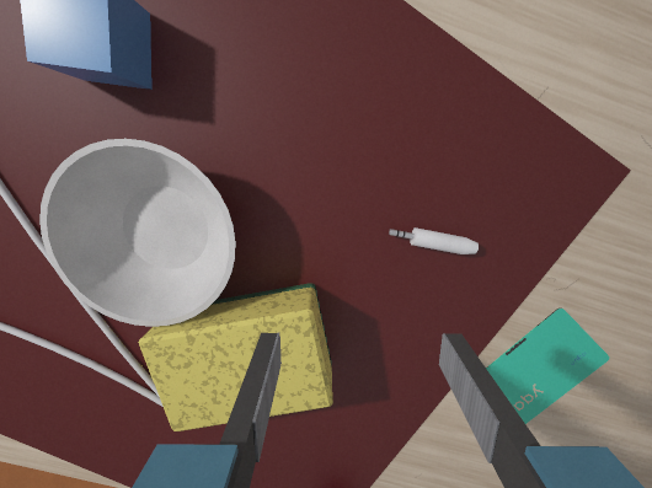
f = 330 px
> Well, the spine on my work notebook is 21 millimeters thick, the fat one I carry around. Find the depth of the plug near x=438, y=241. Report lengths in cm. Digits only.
18.2
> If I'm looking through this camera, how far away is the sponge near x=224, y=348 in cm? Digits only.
16.4
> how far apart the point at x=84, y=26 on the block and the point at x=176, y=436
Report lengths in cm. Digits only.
23.5
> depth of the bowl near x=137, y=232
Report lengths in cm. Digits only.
18.7
